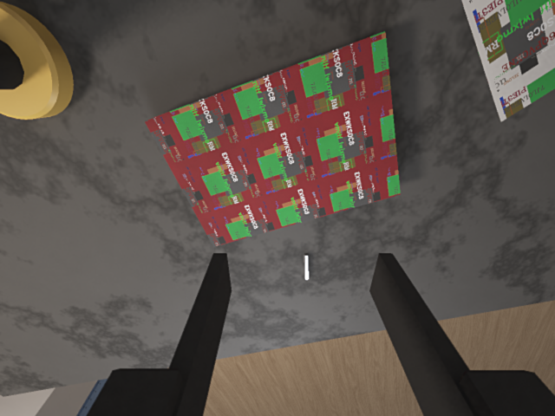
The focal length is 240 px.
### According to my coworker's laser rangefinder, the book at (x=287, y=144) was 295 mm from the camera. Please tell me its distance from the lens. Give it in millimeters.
295 mm

